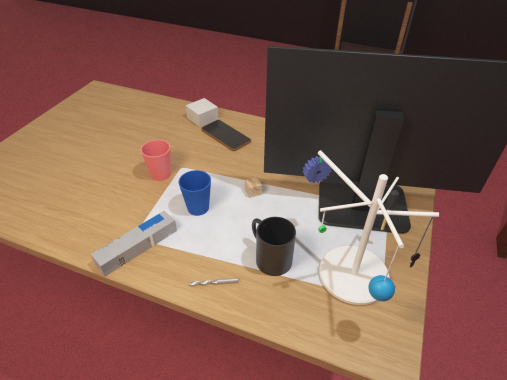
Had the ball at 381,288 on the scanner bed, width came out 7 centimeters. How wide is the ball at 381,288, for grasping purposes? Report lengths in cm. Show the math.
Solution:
True size = 7.0 cm, as given
No estimate is needed, so the answer is 7.0 cm.
